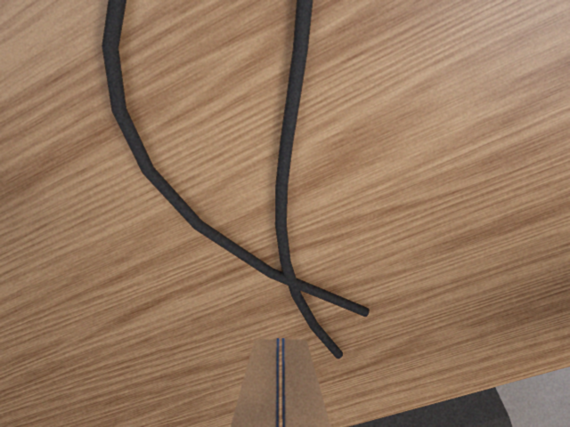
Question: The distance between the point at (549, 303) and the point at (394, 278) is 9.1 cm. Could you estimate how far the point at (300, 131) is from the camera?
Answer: 16.2 cm

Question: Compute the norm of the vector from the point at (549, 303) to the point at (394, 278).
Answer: 9.1 cm

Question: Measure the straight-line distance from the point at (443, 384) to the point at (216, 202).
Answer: 19.9 cm

